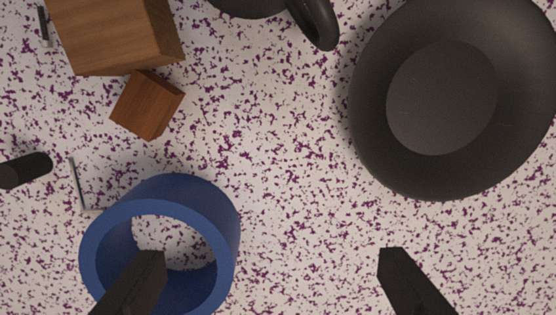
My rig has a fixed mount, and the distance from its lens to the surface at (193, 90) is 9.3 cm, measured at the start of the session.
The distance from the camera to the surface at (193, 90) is 9.3 cm.
